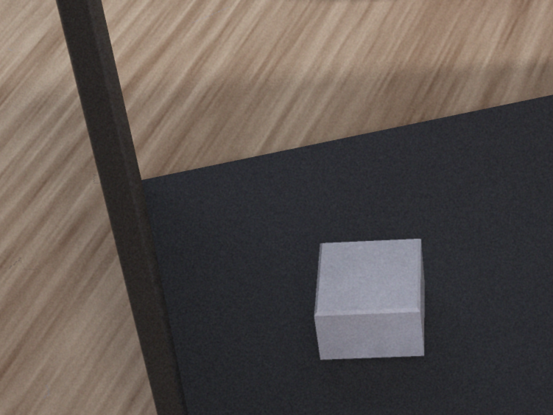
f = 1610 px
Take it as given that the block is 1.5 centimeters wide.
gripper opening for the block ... 1.5 centimeters.
